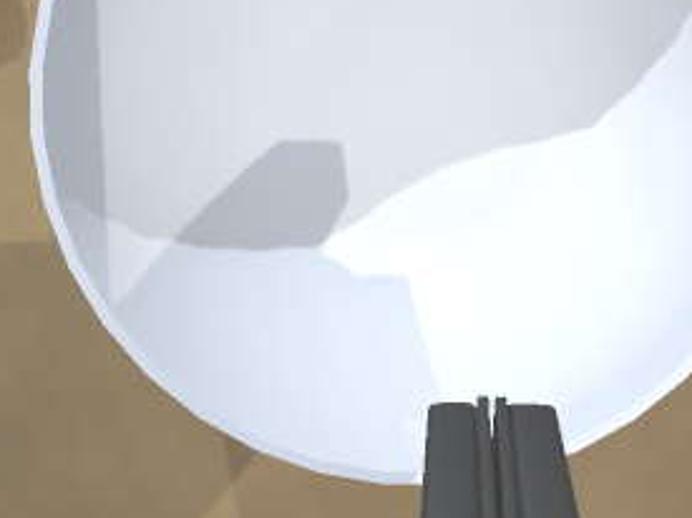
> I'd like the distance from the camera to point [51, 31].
22.3 cm
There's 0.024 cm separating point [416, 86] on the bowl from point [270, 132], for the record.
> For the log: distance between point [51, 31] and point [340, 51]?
8 cm
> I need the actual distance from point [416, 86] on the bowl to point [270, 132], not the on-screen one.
I think there's been a mix-up: it looks like 4.4 cm, not 0.024 cm.
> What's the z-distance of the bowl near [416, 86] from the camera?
26.6 cm
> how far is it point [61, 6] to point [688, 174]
16.2 cm
